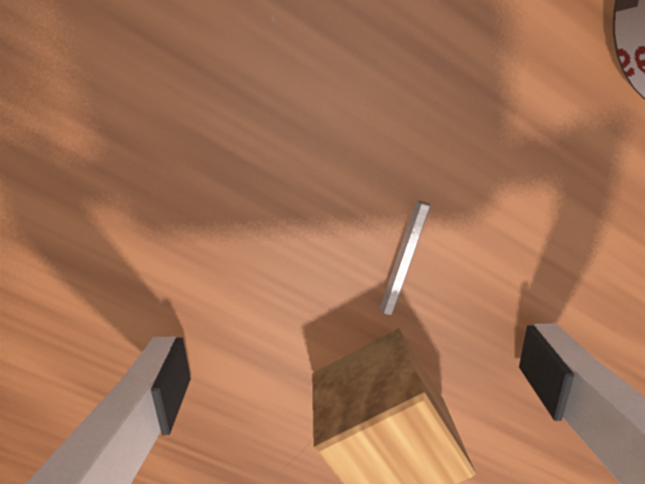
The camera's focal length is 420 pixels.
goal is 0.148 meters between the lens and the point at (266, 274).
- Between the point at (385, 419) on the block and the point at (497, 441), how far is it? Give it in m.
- Roughly 0.068 meters in a straight line.
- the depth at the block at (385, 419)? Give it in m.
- 0.101 meters, roughly.
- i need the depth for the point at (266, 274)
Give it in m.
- Close to 0.12 meters.
